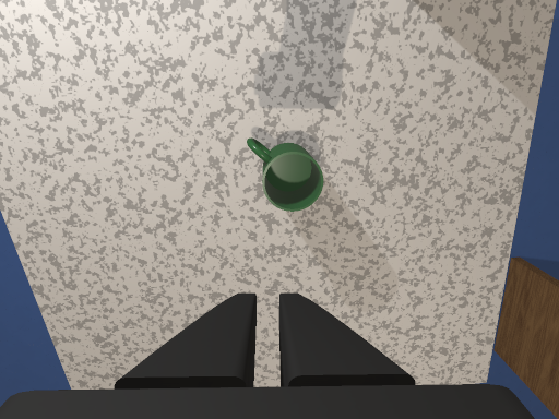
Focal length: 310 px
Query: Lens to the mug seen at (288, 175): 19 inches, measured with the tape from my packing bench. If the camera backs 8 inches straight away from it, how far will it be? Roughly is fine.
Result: 27 inches
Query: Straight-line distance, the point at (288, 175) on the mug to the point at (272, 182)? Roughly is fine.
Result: 1 inch
